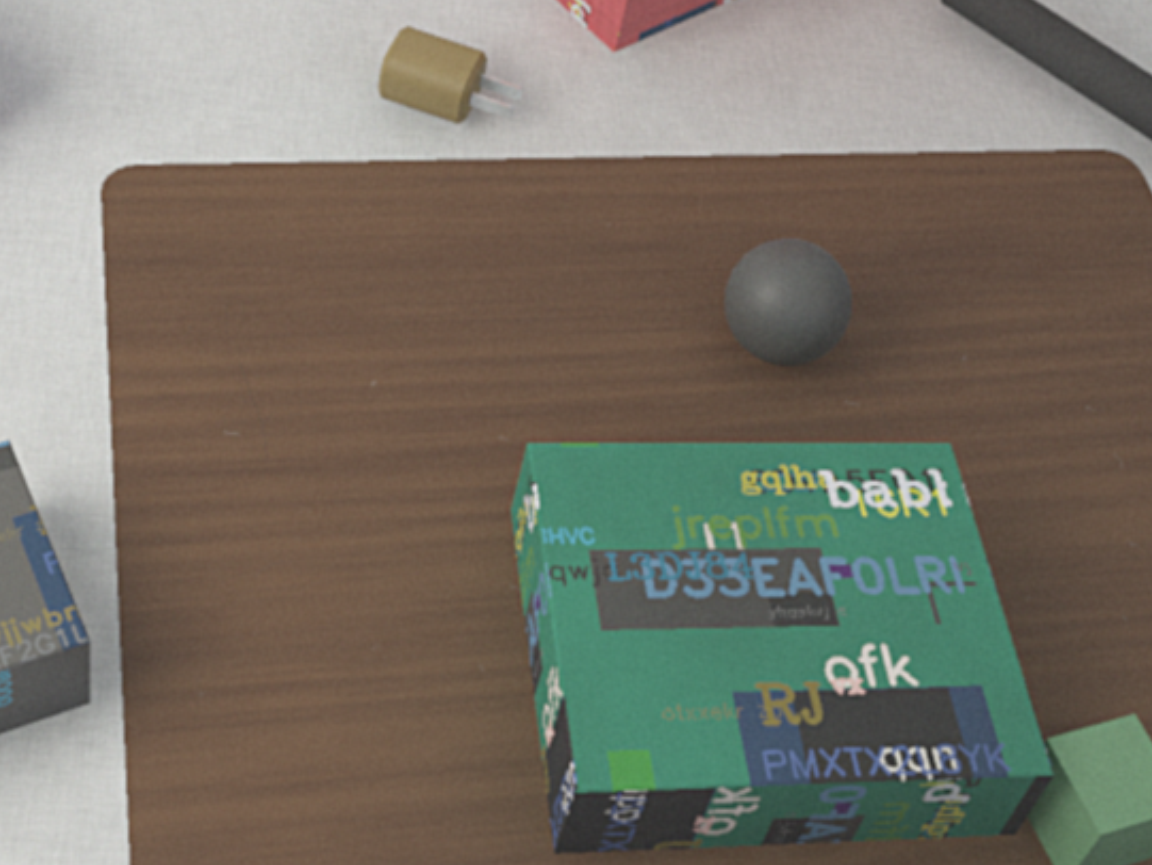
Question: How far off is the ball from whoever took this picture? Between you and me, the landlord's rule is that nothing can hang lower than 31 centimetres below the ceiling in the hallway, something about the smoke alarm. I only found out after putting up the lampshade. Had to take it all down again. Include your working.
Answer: Actual size ≈ 4.7 cm
Opposite edges: (725, 302), (850, 302)
Size in pixels = 850 - 725 = 125 px
Focal length ≈ 2060 px
Distance = focal length · actual size / size in pixels = 2060 · 4.7 / 125 = 77.5 cm
